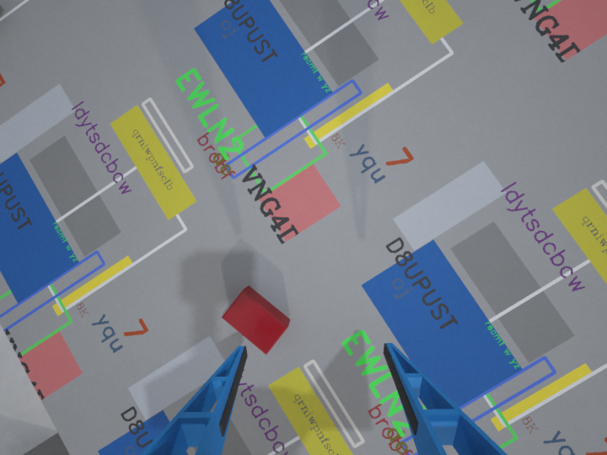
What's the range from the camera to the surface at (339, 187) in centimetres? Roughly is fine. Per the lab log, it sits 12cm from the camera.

The camera is 12cm from the surface at (339, 187).

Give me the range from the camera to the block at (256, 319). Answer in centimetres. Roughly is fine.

The depth is 11cm.

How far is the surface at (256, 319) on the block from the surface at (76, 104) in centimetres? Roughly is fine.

It comes to 16cm.

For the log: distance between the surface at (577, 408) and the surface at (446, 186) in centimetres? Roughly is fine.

Straight line: 12cm.

